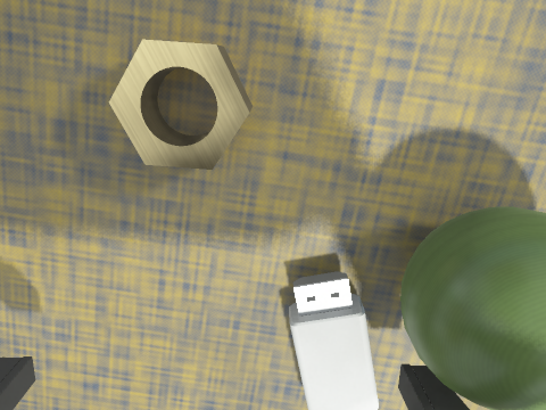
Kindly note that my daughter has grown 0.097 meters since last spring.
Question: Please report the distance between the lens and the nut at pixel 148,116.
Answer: 0.092 meters

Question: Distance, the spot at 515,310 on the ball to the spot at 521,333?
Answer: 0.004 meters

